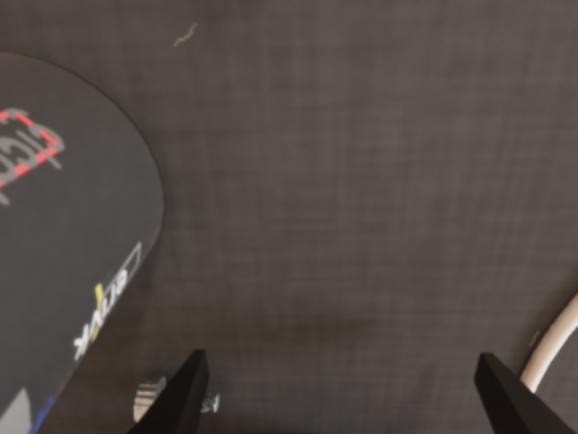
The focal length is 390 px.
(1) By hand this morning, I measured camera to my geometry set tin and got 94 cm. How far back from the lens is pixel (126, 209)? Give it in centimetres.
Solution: Roughly 8 cm.
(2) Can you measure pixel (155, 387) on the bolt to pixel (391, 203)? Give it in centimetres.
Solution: Roughly 10 cm.
